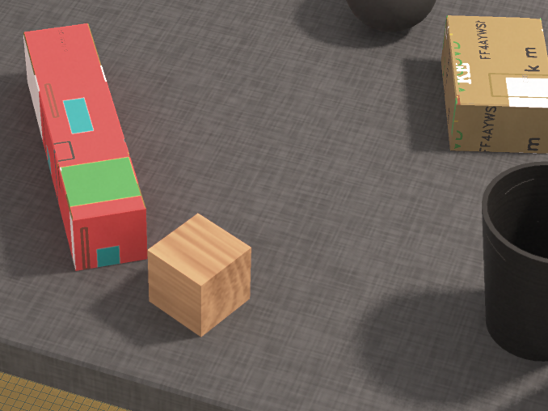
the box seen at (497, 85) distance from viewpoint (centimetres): 106.9
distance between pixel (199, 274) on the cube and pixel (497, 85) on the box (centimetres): 25.8
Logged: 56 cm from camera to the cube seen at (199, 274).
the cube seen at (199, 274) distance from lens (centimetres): 56
